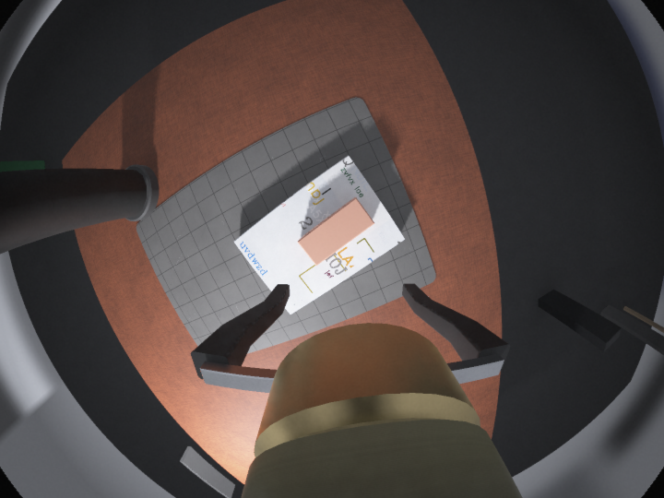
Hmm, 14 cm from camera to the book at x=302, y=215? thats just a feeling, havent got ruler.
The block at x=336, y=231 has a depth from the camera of 27.4 cm.
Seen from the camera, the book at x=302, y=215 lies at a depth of 29.3 cm.
